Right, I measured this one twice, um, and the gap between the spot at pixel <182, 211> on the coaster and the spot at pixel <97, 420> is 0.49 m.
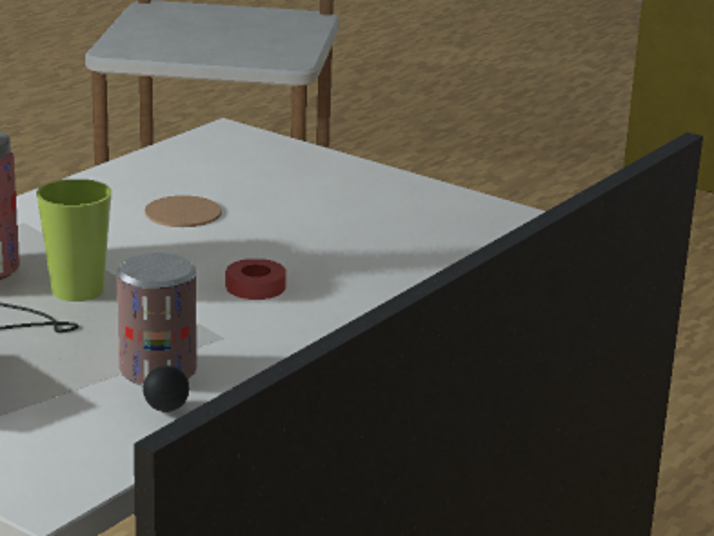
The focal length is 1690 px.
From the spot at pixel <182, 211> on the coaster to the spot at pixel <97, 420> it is 0.49 m.
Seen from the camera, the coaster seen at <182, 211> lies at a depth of 1.96 m.
